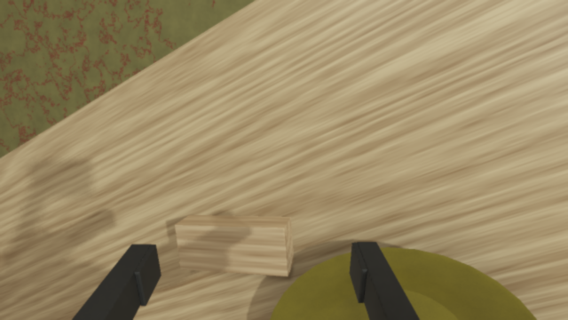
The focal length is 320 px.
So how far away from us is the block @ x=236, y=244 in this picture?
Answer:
229 mm.
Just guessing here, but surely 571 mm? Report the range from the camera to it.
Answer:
229 mm.
